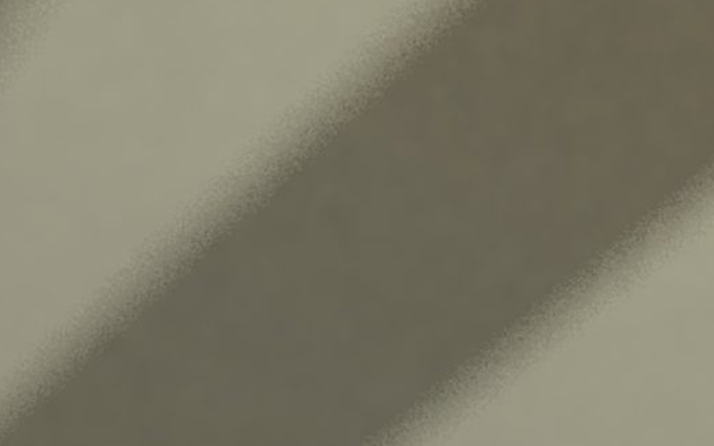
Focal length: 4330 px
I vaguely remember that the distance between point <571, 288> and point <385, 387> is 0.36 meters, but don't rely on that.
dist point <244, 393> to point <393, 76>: 0.18 meters
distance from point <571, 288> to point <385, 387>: 0.09 meters
